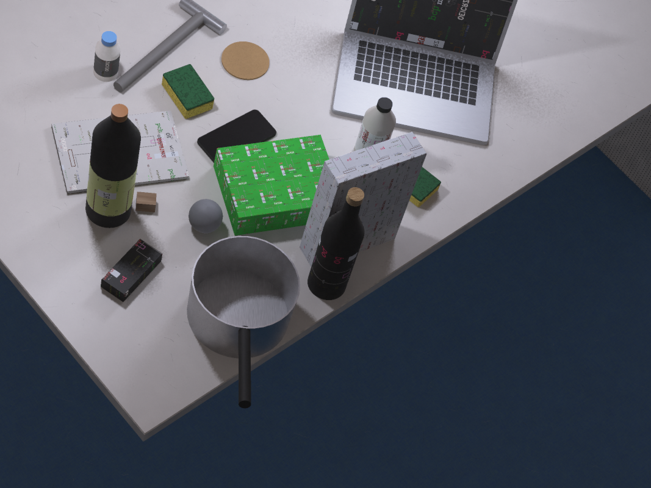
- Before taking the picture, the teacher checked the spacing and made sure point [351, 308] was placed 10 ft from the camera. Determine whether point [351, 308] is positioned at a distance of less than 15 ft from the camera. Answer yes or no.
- yes
